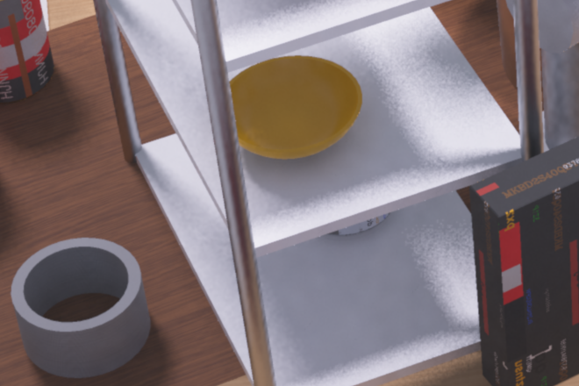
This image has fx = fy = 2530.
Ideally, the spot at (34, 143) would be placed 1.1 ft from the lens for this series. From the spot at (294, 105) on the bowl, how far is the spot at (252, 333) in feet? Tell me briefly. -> 0.5 ft or so.
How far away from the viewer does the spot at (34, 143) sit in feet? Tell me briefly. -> Somewhere near 6.5 ft.
